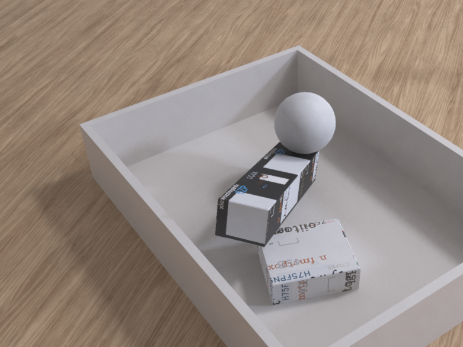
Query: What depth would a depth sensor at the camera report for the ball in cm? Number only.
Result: 67.8
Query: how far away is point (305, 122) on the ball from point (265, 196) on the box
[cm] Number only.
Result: 11.4
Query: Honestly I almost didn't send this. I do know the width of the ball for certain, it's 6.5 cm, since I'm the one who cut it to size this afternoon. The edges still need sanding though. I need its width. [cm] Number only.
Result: 6.5
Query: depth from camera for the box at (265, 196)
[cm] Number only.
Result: 60.5
